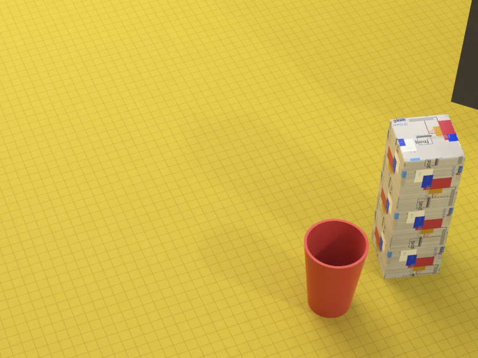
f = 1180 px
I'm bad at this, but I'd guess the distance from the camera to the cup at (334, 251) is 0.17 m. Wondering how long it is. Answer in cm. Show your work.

Distance: about 130.1 cm
Endpoints: (336, 219), (336, 316)
Size in pixels = 316 - 219 = 97 px
Real size = distance * size in pixels / focal length = 130.1 * 97 / 1180 = 10.7 cm
